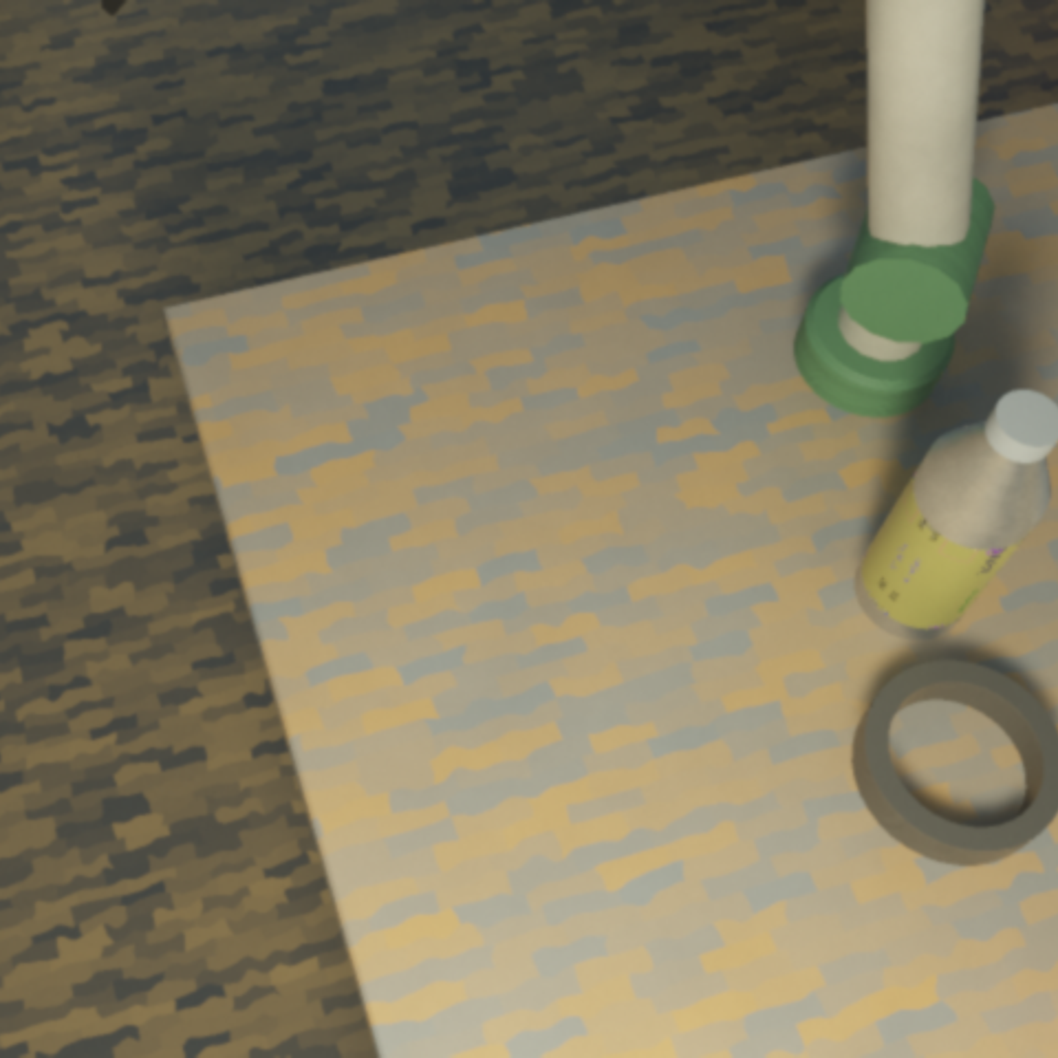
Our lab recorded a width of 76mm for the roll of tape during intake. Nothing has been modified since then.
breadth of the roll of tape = 76mm
